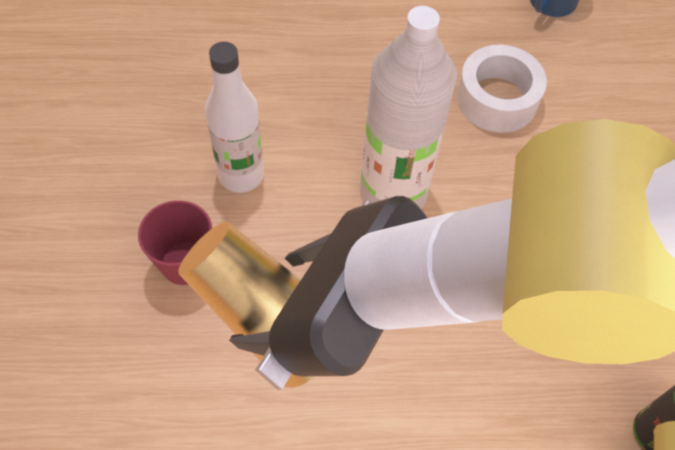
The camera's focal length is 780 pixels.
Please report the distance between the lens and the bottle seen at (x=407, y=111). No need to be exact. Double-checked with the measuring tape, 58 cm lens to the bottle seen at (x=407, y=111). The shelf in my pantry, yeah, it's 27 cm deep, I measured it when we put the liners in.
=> 58 cm.
